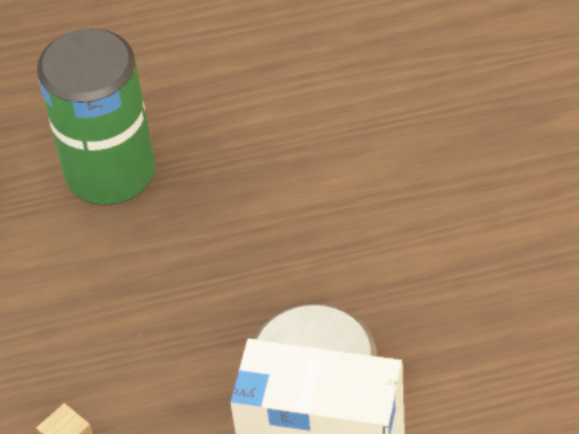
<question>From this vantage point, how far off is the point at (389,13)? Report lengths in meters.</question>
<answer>Approximately 1.47 m</answer>
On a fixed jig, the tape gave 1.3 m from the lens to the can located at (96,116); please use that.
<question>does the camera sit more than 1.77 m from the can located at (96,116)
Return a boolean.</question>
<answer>False</answer>
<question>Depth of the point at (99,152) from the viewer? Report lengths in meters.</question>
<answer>Approximately 1.33 m</answer>
